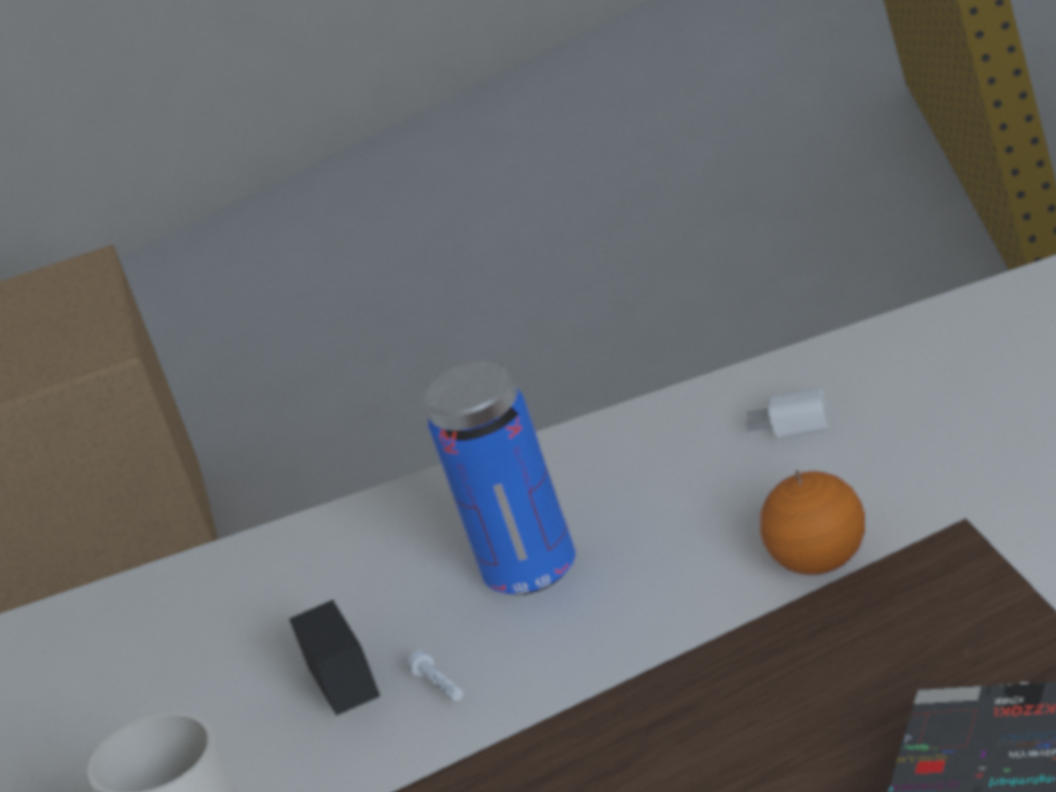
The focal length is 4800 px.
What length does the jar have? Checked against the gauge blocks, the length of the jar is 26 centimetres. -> 26 centimetres
